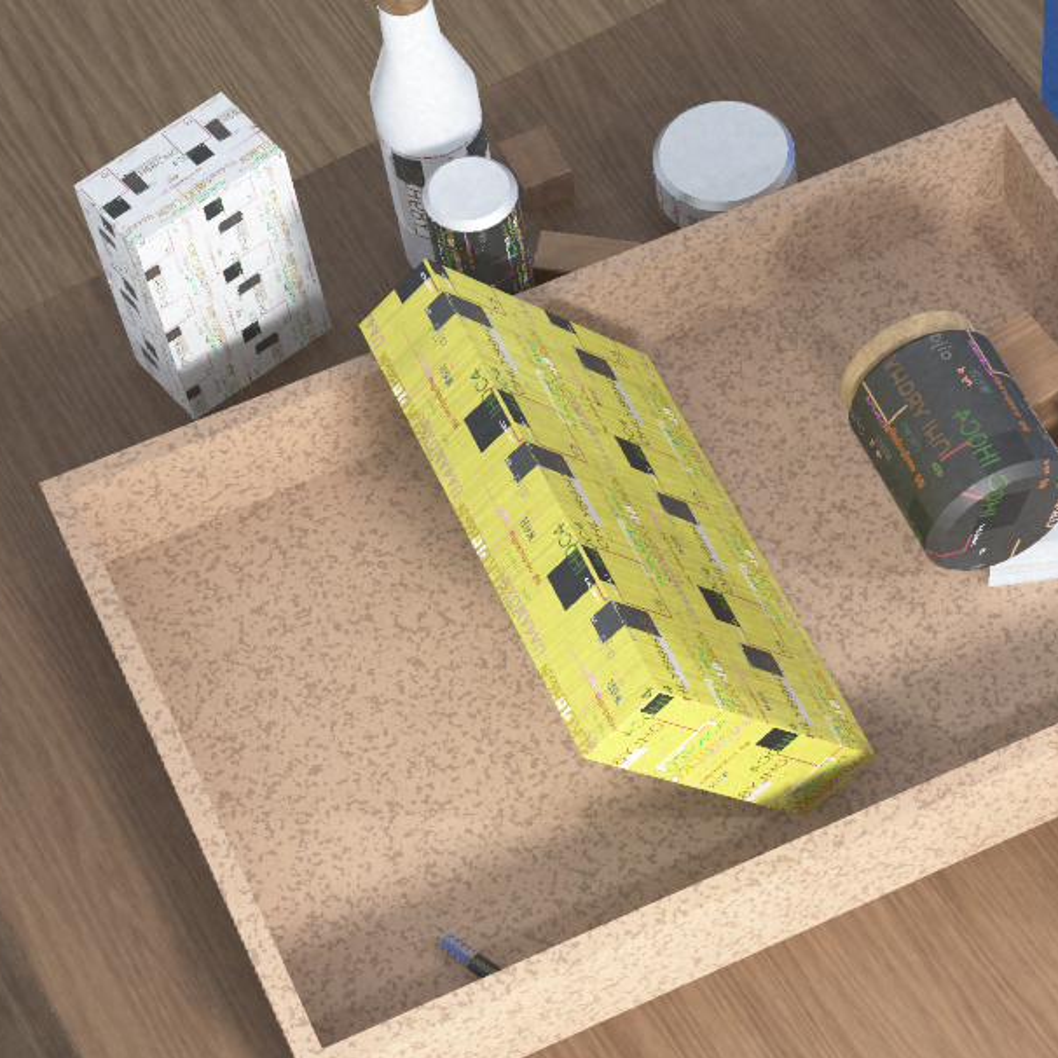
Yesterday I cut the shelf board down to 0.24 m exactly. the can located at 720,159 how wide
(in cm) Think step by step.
Distance from the camera ≈ 196.2 cm
Opposite edges: (654, 181), (786, 129)
Span in pixels = √((786 - 654)² + (181 - 129)²) = 142 px
Focal length ≈ 3300 px
Actual span = distance from the camera × span in pixels / focal length = 196.2 × 142 / 3300 = 8.4 cm
